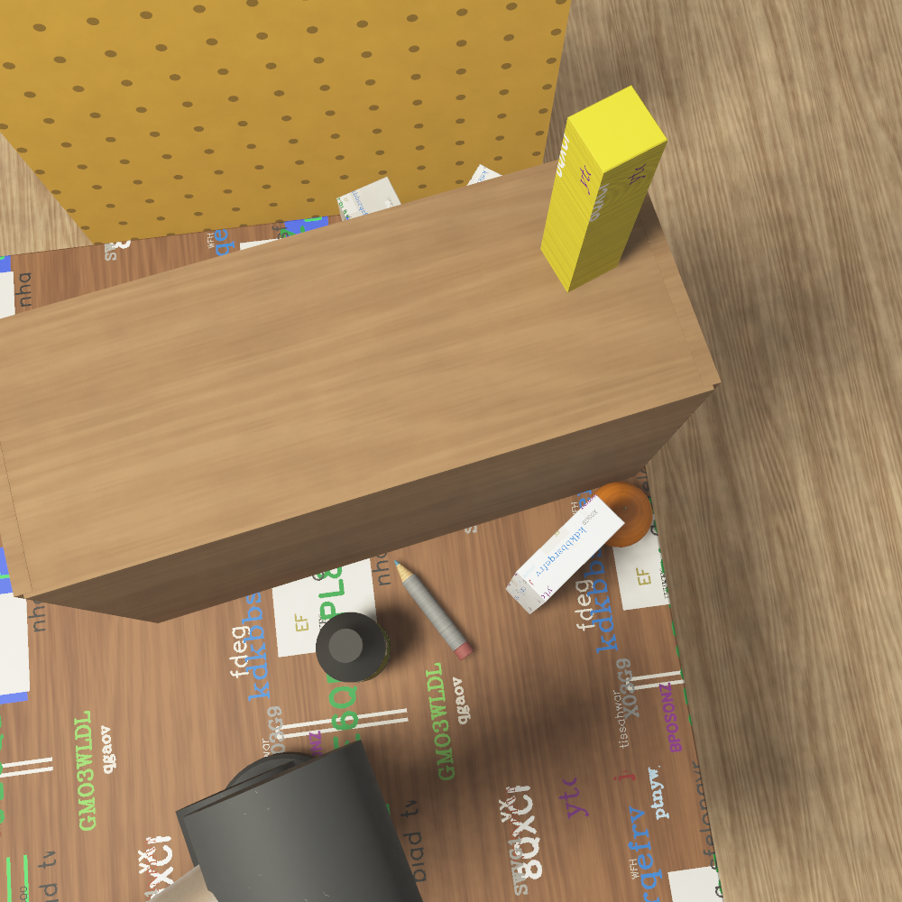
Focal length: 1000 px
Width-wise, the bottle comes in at 6.8 centimetres.
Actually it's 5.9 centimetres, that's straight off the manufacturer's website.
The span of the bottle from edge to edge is 5.9 centimetres.
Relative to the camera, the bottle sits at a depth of 76.9 centimetres.
